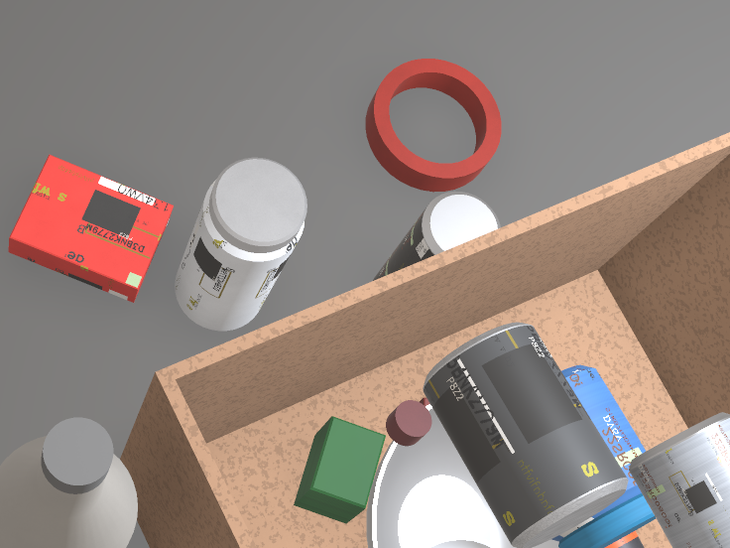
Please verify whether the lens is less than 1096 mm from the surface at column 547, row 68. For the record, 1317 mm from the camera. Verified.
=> no
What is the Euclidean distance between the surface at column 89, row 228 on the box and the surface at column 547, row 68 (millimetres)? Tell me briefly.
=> 482 mm
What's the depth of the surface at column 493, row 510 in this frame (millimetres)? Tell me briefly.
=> 917 mm.
